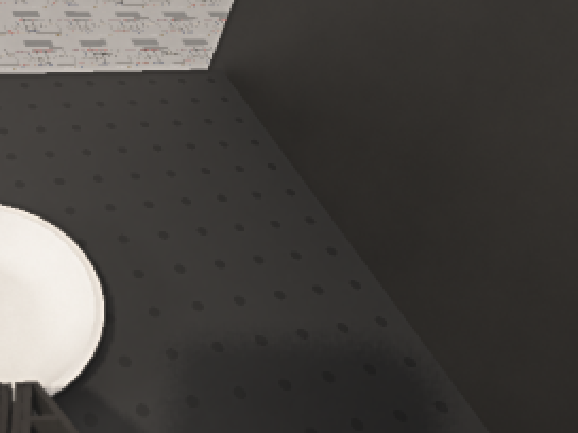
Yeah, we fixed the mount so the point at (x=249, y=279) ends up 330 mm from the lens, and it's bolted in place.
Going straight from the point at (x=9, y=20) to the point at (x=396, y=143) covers 2422 mm.
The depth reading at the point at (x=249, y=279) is 330 mm.
